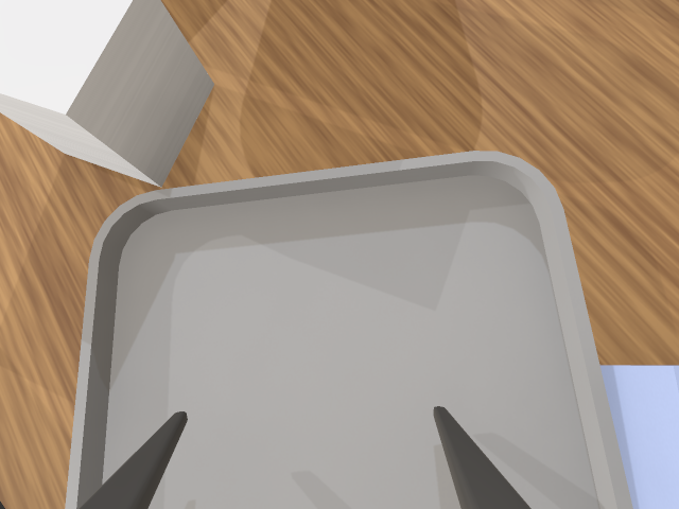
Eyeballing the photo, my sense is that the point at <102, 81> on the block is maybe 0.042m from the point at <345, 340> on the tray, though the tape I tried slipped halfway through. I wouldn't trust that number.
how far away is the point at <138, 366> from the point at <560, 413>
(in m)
The vector from the point at <560, 413> to the point at <138, 366> has a length of 0.14m.
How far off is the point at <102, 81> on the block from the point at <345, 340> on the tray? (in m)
The distance from the point at <345, 340> on the tray to the point at <102, 81> on the block is 0.111m.
